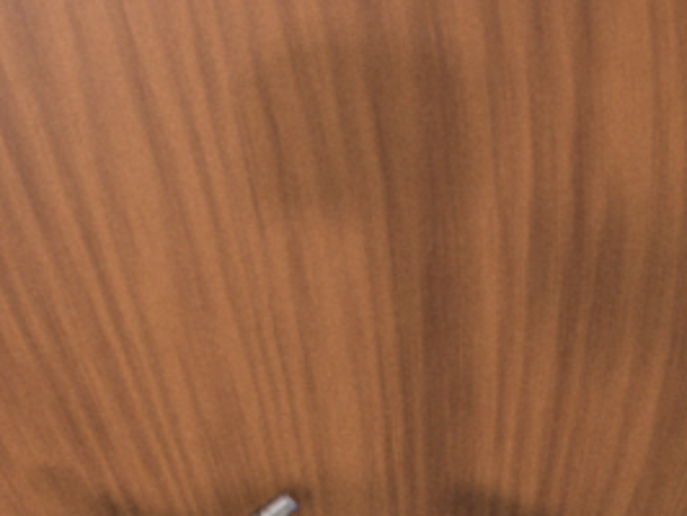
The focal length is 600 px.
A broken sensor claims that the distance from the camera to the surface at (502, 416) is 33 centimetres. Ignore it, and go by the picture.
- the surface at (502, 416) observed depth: 15 centimetres
